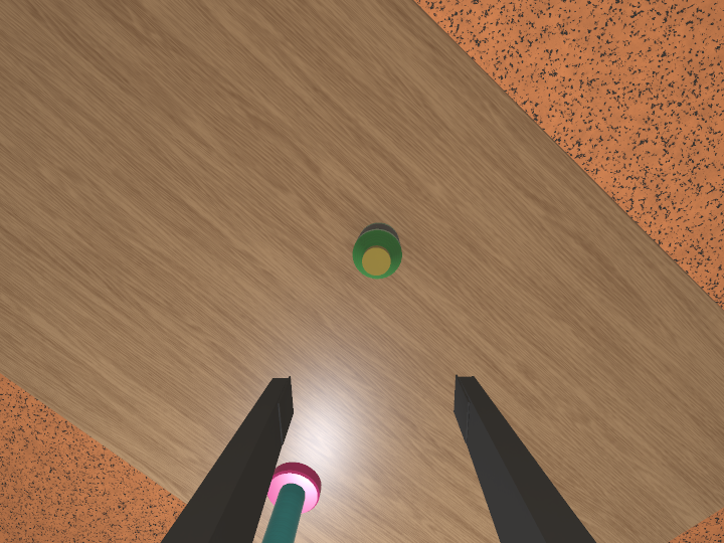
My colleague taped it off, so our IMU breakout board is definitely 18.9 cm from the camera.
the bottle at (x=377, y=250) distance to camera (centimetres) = 35.1
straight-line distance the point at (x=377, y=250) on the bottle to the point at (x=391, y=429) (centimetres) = 33.4
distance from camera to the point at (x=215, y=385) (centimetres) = 54.2
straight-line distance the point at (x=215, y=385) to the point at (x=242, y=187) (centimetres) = 31.6
